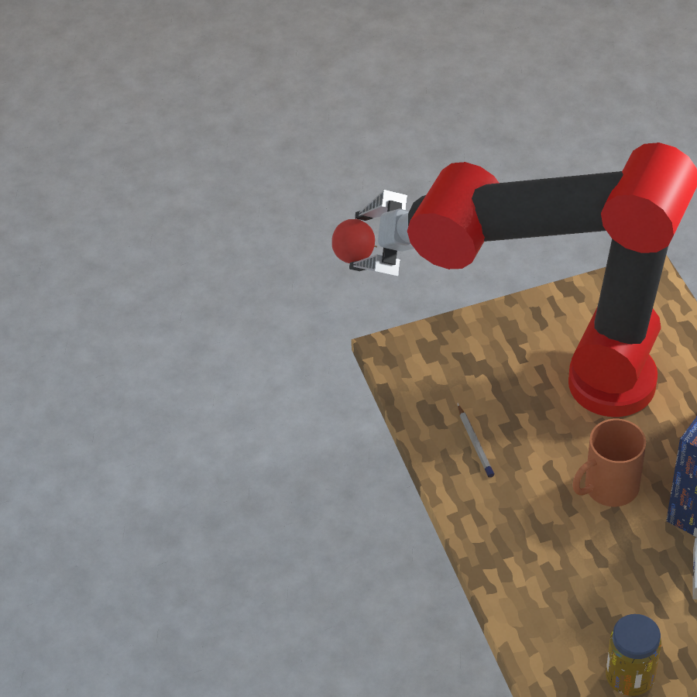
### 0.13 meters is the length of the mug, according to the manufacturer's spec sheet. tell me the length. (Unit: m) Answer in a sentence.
The span of the mug along its longest direction is 0.13 meters.

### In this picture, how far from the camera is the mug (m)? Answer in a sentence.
The camera sees the mug at a depth of 2.49 meters.

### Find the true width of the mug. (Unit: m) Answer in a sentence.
Edge to edge, the mug spans 0.08 meters.

